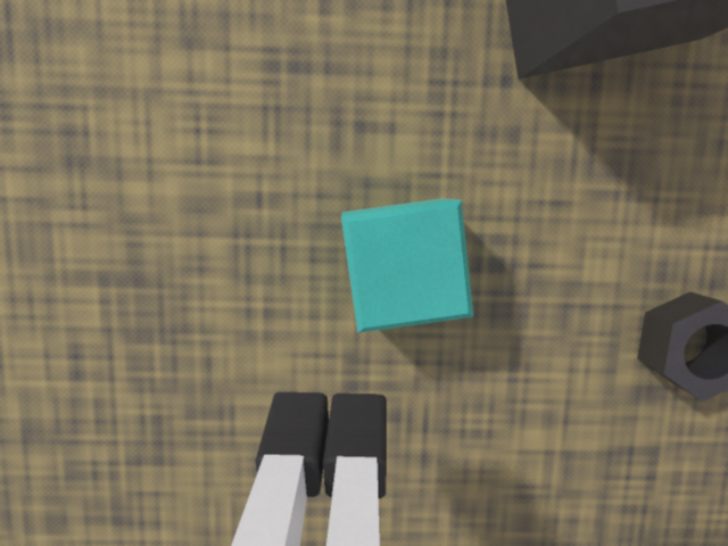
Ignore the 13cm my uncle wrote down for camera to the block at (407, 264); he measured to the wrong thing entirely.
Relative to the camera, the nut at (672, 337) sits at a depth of 13.9cm.
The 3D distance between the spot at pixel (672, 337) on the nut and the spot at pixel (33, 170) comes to 18.5cm.
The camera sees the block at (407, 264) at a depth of 11.8cm.
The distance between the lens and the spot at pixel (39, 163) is 14cm.
